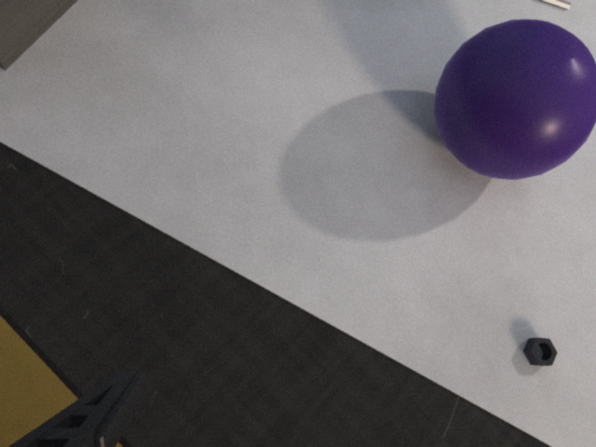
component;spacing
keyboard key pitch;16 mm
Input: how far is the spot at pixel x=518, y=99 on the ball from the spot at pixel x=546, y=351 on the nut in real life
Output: 94 mm.
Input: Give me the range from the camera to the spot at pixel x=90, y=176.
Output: 164 mm.
